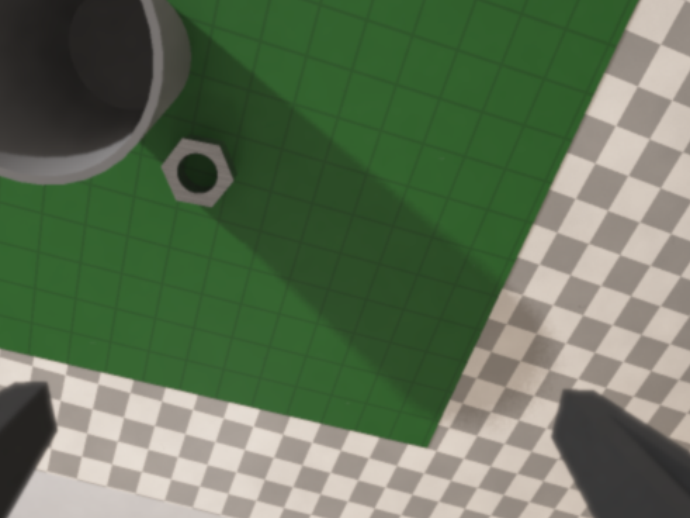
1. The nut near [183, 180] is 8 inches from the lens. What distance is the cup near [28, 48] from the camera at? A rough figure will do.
About 7 inches
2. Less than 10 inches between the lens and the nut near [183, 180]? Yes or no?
Yes
